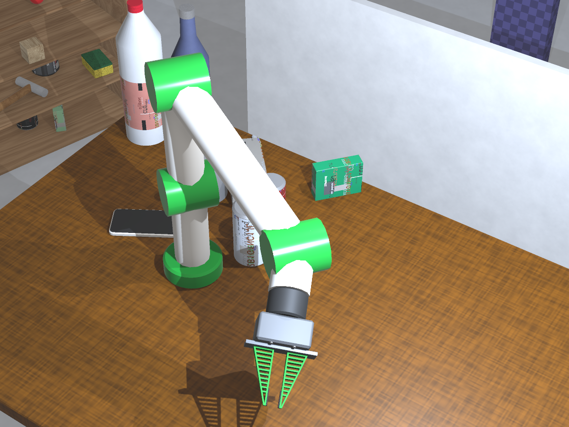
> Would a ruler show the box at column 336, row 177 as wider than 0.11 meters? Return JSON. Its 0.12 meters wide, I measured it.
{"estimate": true}
